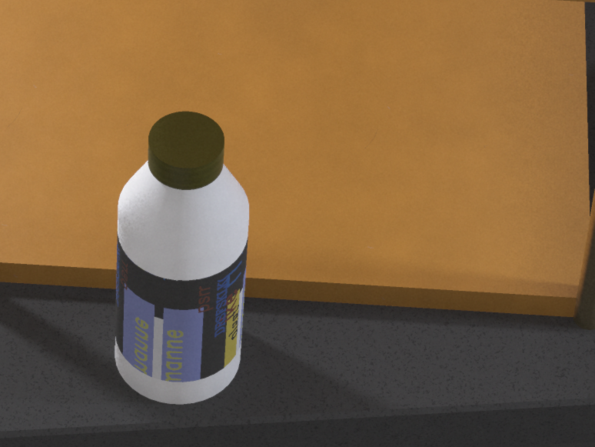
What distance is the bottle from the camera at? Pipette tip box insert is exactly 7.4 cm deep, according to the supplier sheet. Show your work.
Actual size ≈ 5.2 cm
Endpoints: (117, 255), (246, 259)
Size in pixels = sqrt((246 - 117)^2 + (259 - 255)^2) = 129 px
Focal length ≈ 3650 px
Depth = focal length * actual size / size in pixels = 3650 * 5.2 / 129 = 147.1 cm
